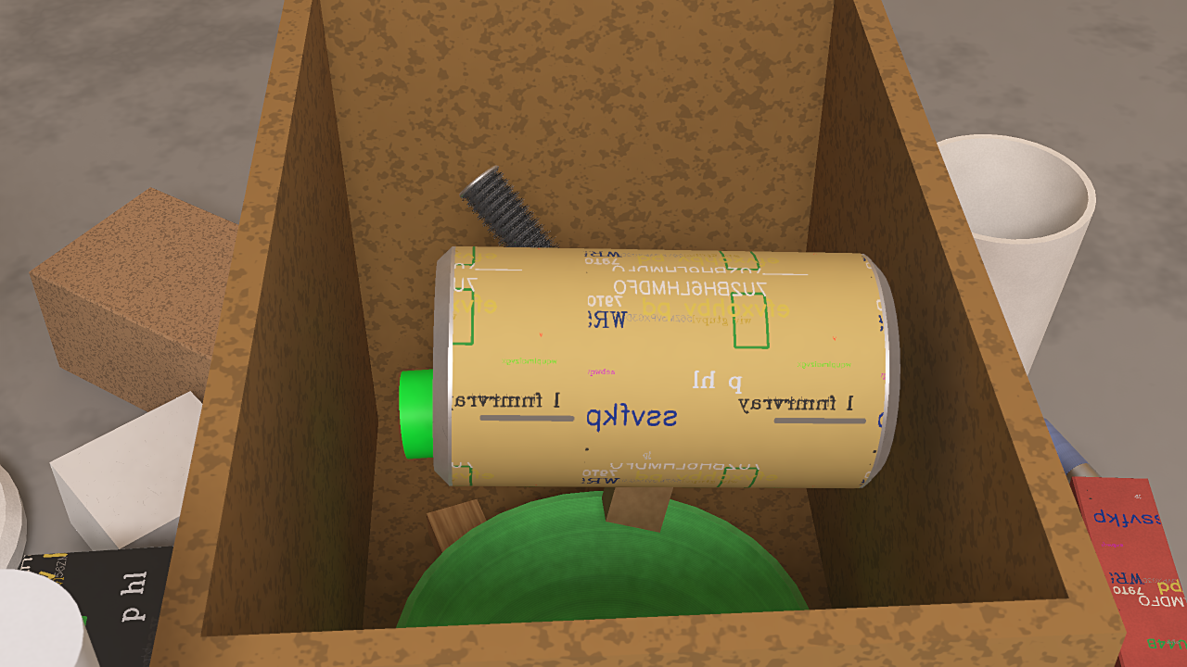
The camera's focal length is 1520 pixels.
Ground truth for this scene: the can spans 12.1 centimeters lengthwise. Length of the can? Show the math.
Real size = 12.1 cm (as stated)
No estimate is needed, so the answer is 12.1 cm.
